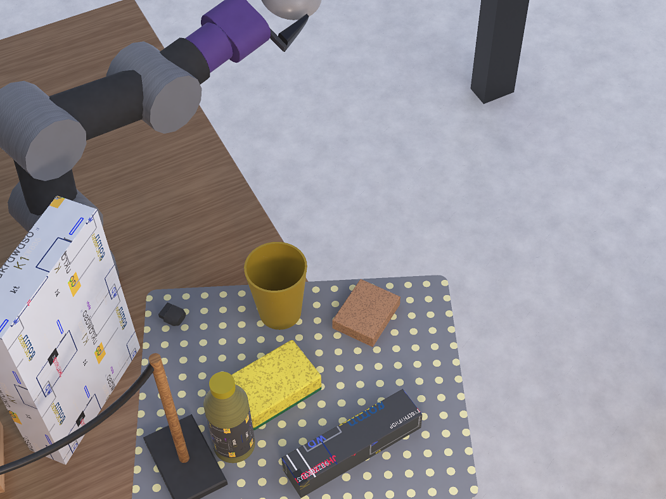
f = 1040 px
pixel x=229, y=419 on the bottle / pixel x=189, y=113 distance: 415mm
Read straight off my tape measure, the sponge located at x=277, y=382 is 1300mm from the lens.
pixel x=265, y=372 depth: 1309mm
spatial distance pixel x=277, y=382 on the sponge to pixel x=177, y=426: 161mm
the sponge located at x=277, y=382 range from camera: 1300mm
